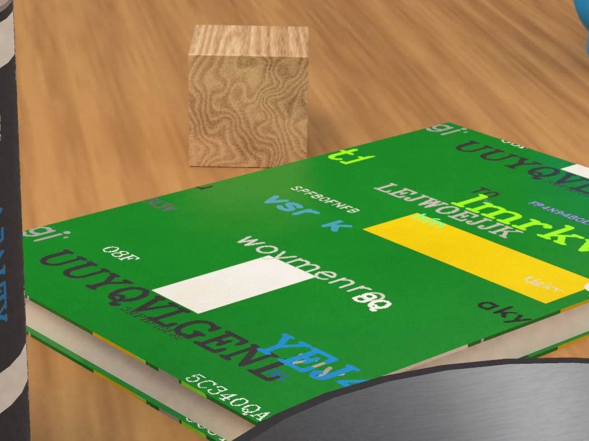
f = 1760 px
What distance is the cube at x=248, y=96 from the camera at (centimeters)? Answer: 59.8
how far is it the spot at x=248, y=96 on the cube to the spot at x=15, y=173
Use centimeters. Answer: 26.4
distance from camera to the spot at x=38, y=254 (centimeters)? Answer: 49.6
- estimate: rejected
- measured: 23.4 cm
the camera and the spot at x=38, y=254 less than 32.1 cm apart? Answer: yes
